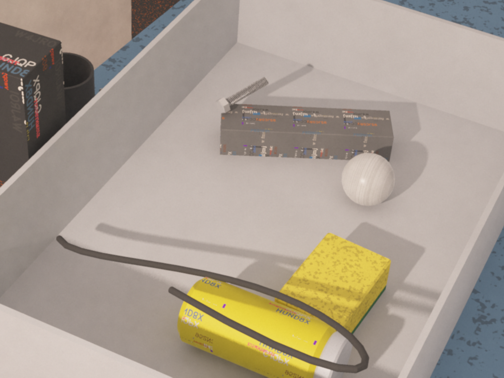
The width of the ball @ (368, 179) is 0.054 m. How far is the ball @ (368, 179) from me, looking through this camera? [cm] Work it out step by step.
Real size = 5.4 cm (your figure)
Opposite edges: (342, 179), (394, 179)
Size in the image = 394 - 342 = 52 px
Focal length ≈ 1170 px
Depth = focal length × real size / size in the image = 1170 × 5.4 / 52 = 121.5 cm
